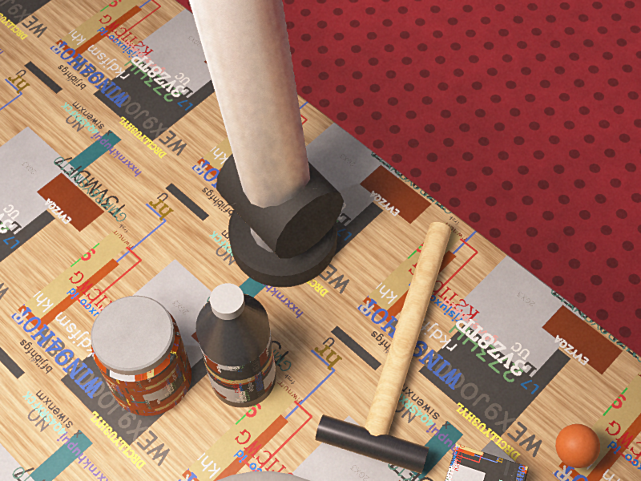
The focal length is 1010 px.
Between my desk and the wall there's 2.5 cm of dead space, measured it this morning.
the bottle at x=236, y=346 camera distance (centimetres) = 92.5
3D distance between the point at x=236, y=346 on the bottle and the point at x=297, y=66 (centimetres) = 142.5
